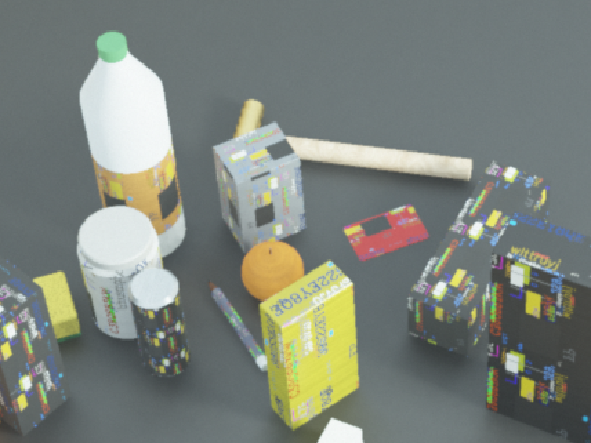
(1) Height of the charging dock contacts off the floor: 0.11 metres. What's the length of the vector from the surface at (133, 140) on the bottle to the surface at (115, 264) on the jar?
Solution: approx. 0.13 metres
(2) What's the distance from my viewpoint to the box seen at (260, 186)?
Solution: approx. 2.1 metres
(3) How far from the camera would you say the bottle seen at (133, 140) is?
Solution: approx. 2.01 metres
